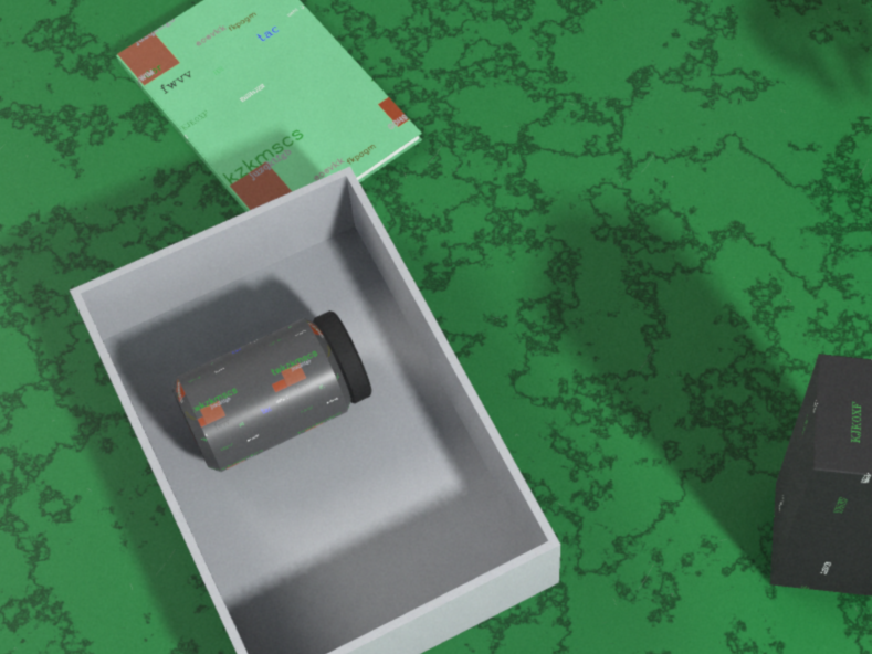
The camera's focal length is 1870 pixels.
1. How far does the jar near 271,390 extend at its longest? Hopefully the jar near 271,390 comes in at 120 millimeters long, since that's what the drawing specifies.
115 millimeters
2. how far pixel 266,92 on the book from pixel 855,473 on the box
559 millimeters
